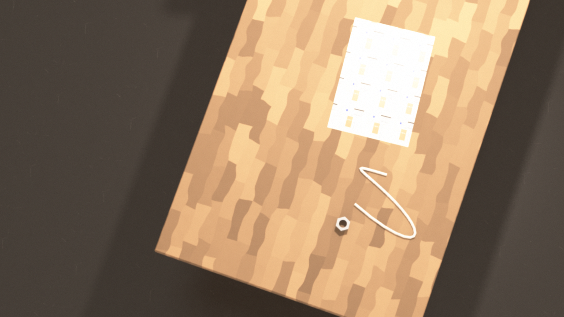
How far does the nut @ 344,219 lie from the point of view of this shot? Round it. 462 cm
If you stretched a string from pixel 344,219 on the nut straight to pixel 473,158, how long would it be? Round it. 37 cm
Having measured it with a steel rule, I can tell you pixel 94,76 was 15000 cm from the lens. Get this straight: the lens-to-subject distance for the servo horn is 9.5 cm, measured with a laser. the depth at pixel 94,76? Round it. That 15000 cm doesn't fit this picture. I'd estimate 538 cm.
